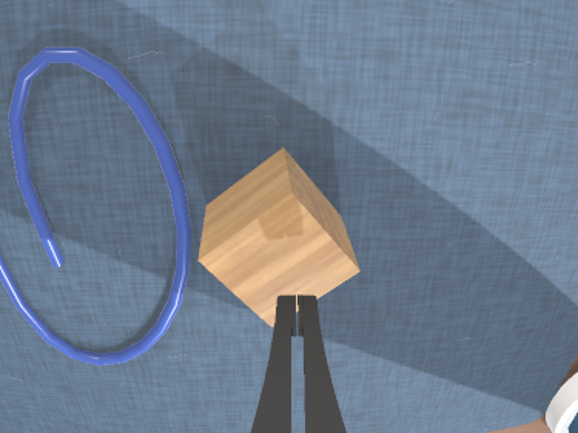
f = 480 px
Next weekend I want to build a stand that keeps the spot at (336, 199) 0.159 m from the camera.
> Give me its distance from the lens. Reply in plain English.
About 0.205 m from the camera.
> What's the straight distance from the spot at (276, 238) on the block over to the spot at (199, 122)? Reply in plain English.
Just about 0.057 m.
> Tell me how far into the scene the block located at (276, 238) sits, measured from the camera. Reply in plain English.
The camera is 0.163 m from the block located at (276, 238).
